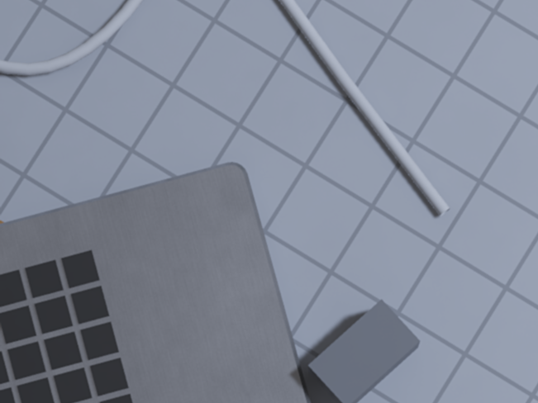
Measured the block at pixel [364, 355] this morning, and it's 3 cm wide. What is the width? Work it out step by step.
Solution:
True span = 3.0 cm (given)
Answer: 3.0 cm
